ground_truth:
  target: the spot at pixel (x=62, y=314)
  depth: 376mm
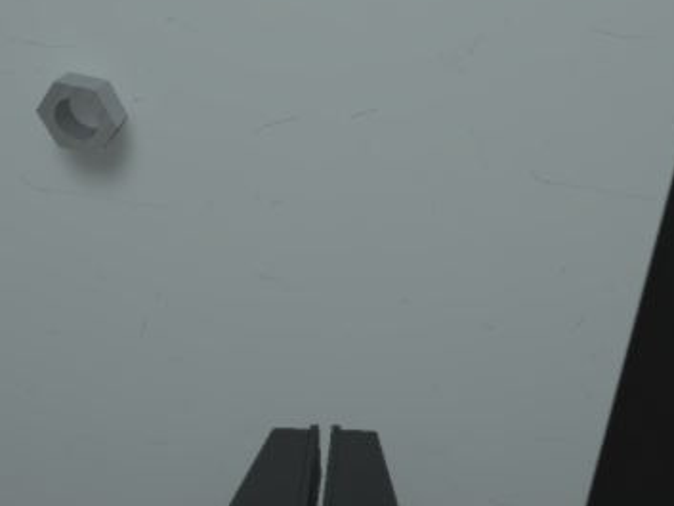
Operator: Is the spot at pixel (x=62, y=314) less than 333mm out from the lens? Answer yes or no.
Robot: no
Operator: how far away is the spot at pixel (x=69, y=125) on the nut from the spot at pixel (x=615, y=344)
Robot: roughly 321mm
